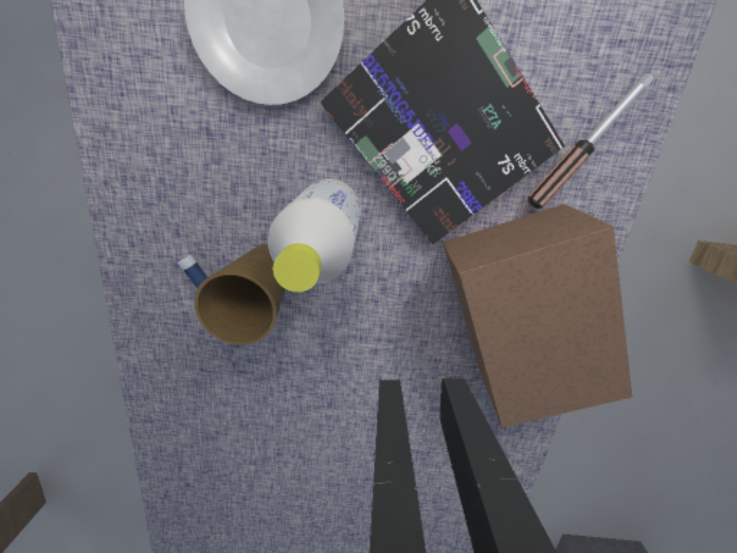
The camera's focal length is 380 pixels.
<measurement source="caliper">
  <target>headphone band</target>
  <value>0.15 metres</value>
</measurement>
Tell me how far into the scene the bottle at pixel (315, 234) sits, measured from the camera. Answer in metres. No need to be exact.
The camera sees the bottle at pixel (315, 234) at a depth of 0.27 metres.
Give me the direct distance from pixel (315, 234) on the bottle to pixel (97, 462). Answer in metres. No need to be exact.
The segment joining pixel (315, 234) on the bottle and pixel (97, 462) has a length of 2.24 metres.
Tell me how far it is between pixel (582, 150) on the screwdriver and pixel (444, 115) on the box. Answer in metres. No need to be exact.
The segment joining pixel (582, 150) on the screwdriver and pixel (444, 115) on the box has a length of 0.14 metres.
